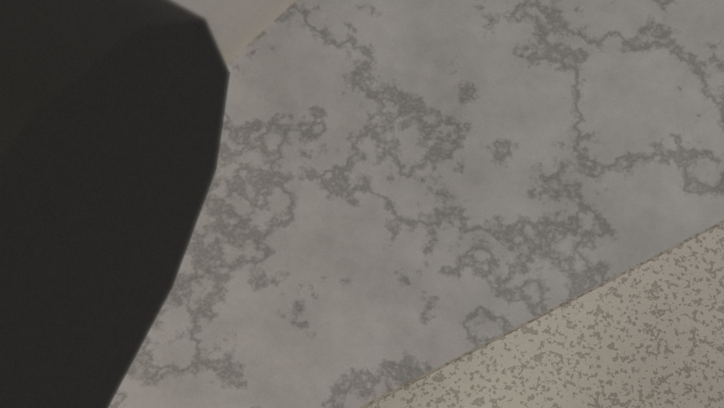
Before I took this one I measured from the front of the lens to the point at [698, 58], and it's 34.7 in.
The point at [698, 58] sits 34.7 in from the camera.
